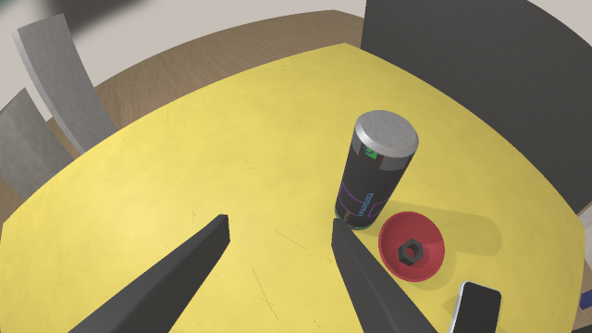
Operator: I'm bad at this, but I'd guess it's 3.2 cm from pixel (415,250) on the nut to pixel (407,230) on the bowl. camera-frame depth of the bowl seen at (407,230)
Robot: The depth is 23.8 cm.
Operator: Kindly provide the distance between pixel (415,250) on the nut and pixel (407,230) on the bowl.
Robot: That's roughly 2.8 cm.
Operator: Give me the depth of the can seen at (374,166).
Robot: Roughly 15.9 cm from the viewpoint.
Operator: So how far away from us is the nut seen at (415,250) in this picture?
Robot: Estimated at 21.7 cm.
